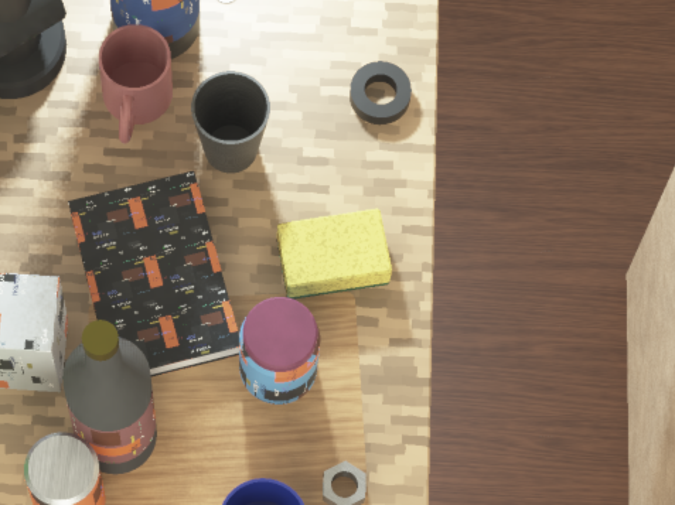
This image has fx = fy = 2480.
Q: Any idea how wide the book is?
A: 12 centimetres
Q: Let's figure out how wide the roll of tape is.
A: 6 centimetres
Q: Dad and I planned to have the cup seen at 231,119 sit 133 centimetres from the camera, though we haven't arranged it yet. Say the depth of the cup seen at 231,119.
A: 241 centimetres
